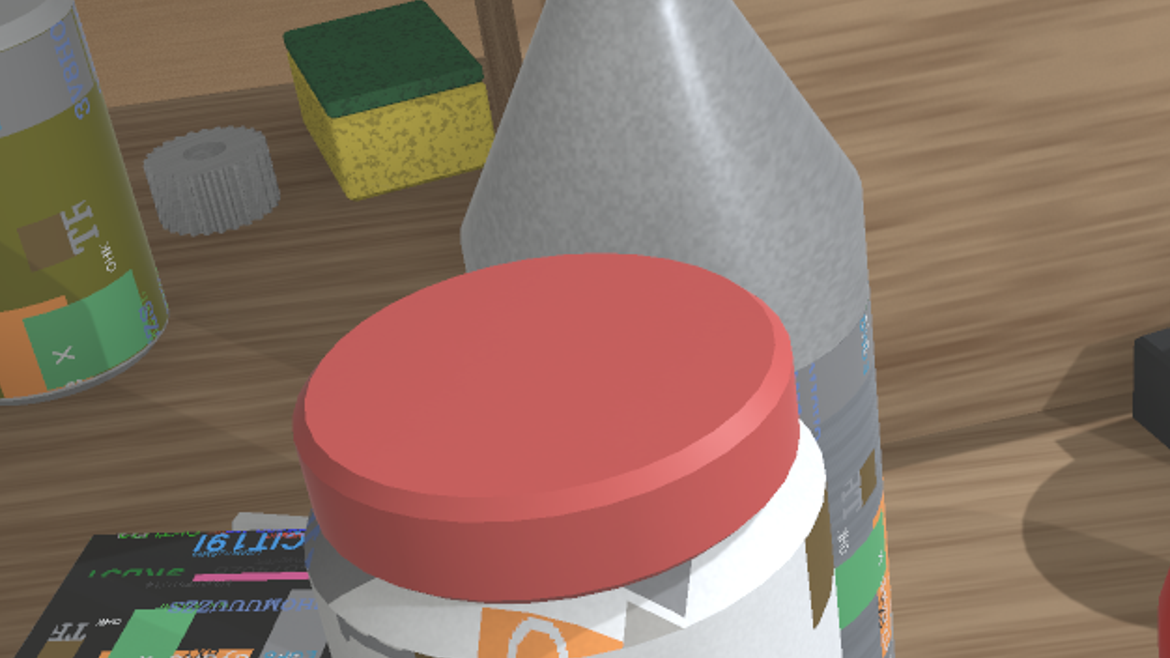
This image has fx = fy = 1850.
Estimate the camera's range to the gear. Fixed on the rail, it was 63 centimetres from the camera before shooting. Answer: 63 centimetres
